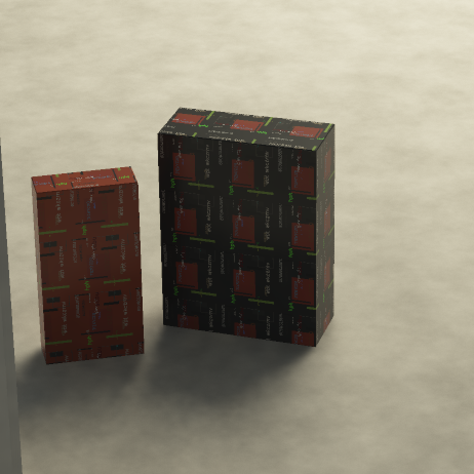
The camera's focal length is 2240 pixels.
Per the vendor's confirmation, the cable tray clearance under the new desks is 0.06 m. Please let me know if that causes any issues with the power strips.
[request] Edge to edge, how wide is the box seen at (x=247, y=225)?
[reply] Roughly 0.17 m.
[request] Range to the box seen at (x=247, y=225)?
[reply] Roughly 2.15 m.
